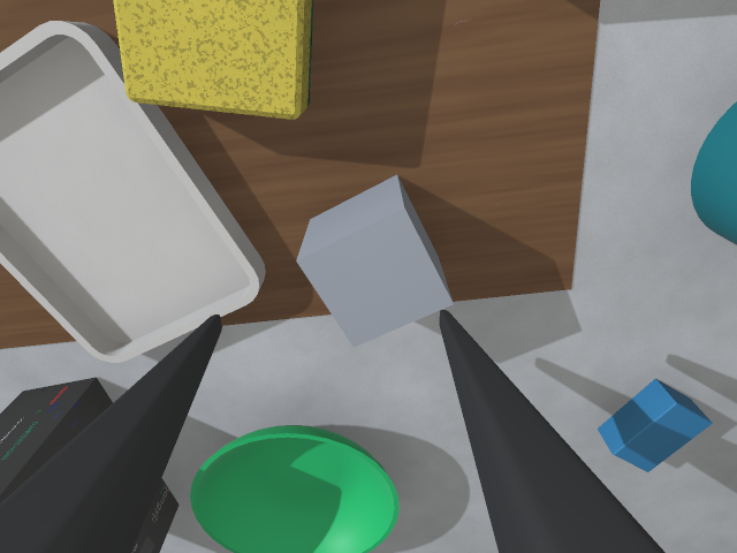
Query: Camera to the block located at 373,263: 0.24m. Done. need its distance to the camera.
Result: It's 0.24m away.
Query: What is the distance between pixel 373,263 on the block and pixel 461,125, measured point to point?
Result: It comes to 0.104m.
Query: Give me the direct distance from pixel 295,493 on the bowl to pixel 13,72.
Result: It comes to 0.382m.
